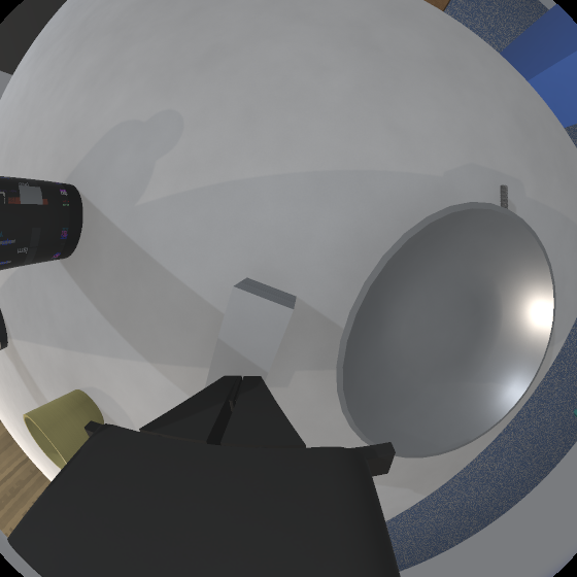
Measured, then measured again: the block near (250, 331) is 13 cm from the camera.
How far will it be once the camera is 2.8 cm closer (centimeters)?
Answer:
10.2 cm
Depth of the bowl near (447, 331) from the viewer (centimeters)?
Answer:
About 14.6 cm
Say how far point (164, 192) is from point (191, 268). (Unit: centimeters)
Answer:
About 5.9 cm
